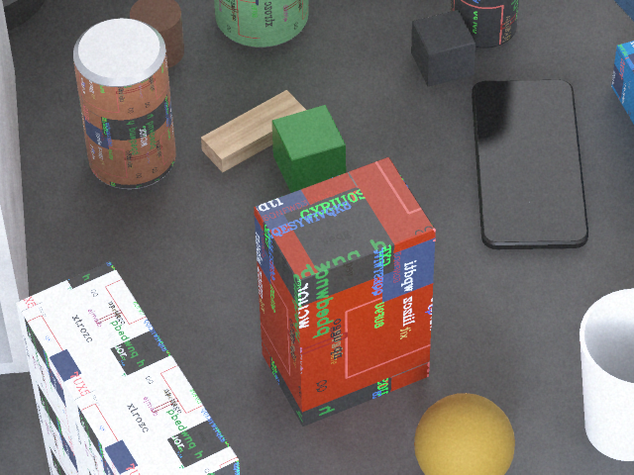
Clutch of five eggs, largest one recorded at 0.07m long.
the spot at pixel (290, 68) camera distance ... 1.72m.
